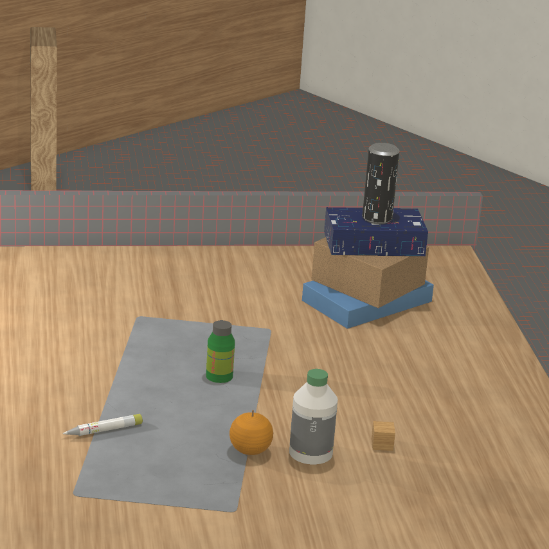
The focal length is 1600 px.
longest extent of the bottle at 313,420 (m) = 0.14
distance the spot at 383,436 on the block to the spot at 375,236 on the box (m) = 0.47
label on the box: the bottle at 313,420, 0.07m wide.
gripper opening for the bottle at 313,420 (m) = 0.07
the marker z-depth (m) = 2.59
